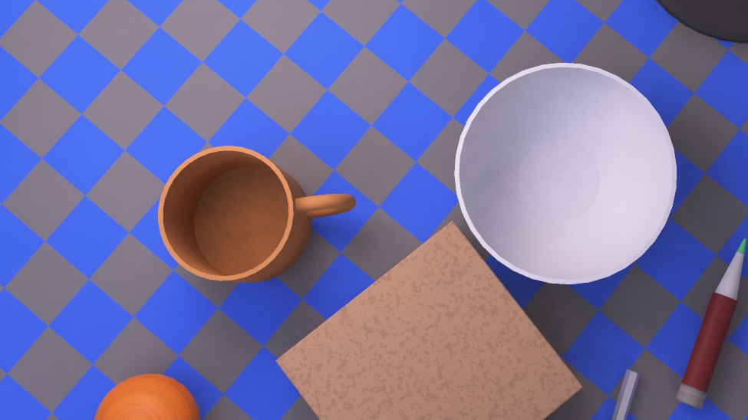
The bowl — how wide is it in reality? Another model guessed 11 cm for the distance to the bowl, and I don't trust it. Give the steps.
Depth ~ 80.0 cm
Edge pixels: (467, 222), (664, 124)
Size in pixels = sqrt((664 - 467)**2 + (222 - 124)**2) = 220 px
Focal length ~ 1170 px
Actual size = depth * size in pixels / focal length = 80.0 * 220 / 1170 = 15.0 cm
